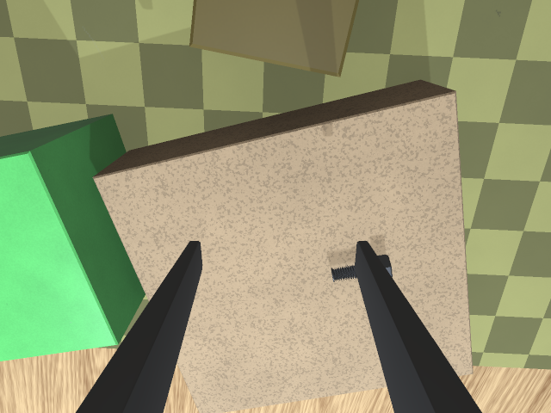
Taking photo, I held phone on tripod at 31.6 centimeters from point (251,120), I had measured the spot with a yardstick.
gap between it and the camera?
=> 31.6 centimeters
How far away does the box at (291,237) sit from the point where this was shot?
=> about 27.9 centimeters
